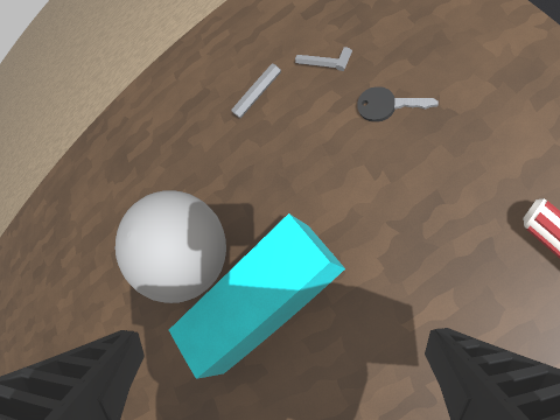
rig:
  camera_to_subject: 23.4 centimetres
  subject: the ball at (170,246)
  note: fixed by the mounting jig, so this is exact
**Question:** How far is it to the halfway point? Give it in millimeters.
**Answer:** 117 millimetres

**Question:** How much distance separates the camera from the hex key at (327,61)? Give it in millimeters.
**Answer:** 303 millimetres

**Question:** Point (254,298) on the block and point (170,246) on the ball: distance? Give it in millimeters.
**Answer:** 66 millimetres

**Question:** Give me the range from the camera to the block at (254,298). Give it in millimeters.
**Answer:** 241 millimetres

